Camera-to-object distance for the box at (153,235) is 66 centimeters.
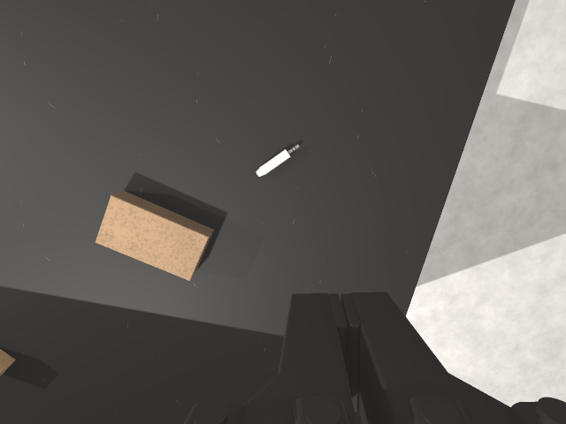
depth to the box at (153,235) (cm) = 66
